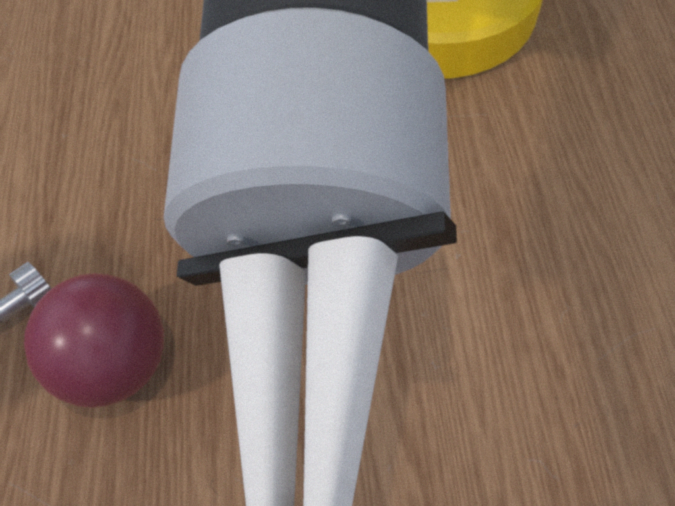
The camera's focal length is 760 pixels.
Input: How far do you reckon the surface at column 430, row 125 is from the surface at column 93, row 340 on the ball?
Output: 16.6 centimeters.
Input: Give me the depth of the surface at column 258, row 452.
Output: 19.5 centimeters.
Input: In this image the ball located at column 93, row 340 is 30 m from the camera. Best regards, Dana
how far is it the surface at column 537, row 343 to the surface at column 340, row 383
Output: 19.3 centimeters.
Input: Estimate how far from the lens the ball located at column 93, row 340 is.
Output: Roughly 29.6 centimeters. The 30 m figure must have the wrong number or unit.
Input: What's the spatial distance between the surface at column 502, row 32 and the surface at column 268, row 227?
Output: 27.3 centimeters.
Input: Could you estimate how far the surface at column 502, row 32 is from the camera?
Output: 42.8 centimeters.
